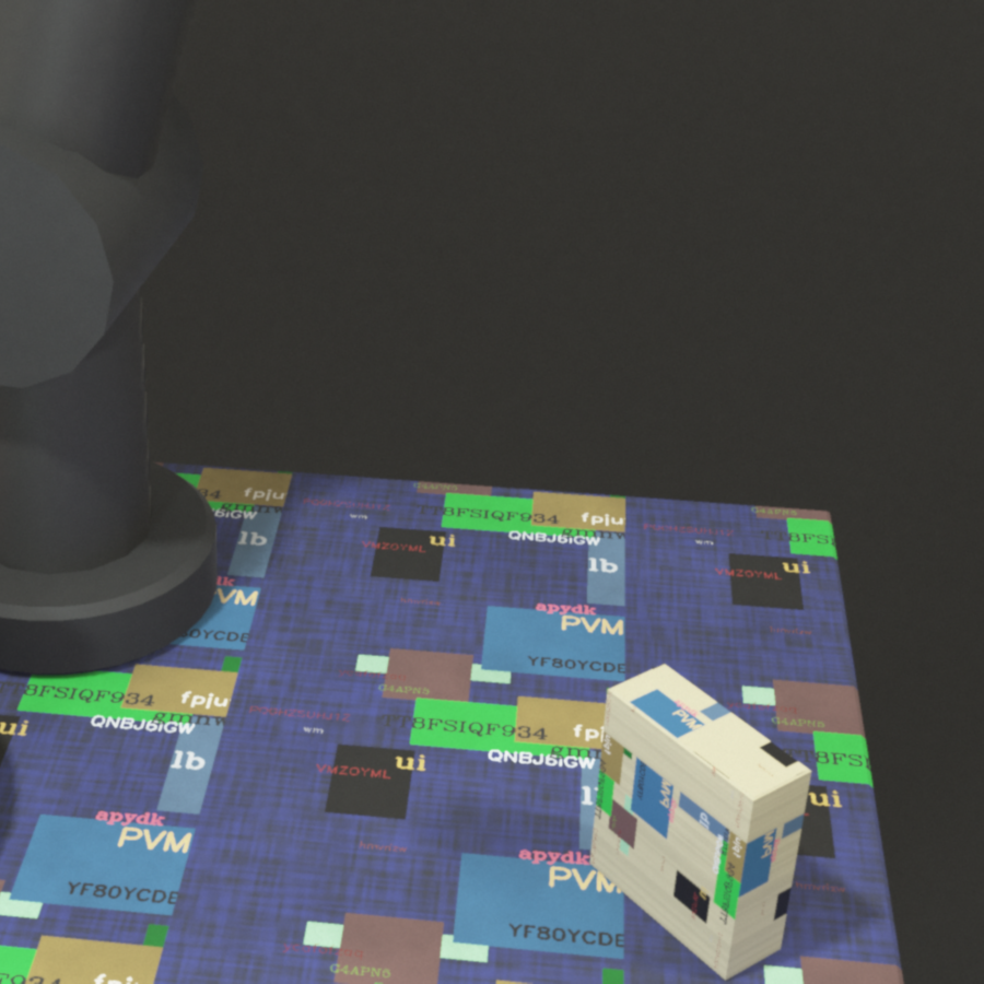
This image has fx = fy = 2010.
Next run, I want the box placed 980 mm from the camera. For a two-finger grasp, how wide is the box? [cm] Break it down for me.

Distance ≈ 70.4 cm
Opposite edges: (601, 754), (789, 891)
Apparent size = √((789 - 601)² + (891 - 754)²) = 233 px
Actual size = distance × apparent size / focal length = 70.4 × 233 / 2010 = 8.2 cm
